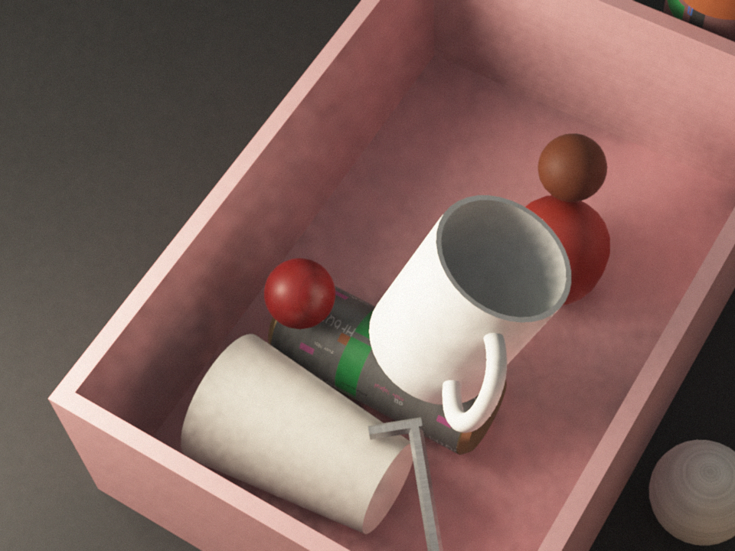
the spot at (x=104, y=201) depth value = 929 mm.
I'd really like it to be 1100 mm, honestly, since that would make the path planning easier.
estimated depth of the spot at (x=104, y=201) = 929 mm.
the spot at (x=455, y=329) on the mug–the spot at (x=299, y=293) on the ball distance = 106 mm.
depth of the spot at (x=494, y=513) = 804 mm.
